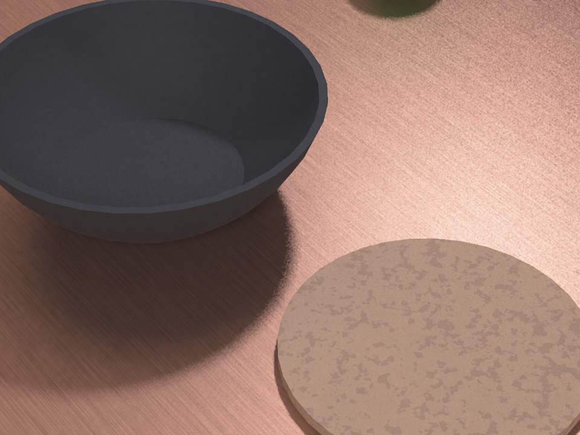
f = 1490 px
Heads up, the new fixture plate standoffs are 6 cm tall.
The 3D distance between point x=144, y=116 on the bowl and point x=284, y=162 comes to 9 cm.
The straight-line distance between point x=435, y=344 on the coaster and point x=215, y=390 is 7 cm.
